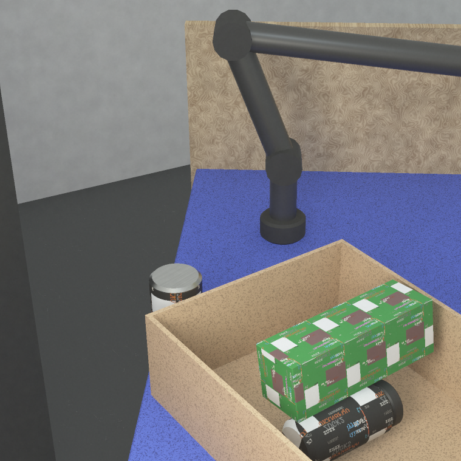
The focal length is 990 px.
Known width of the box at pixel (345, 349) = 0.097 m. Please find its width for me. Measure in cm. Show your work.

Physical size = 9.7 cm, as given
There's nothing to calculate: the width is 9.7 cm.
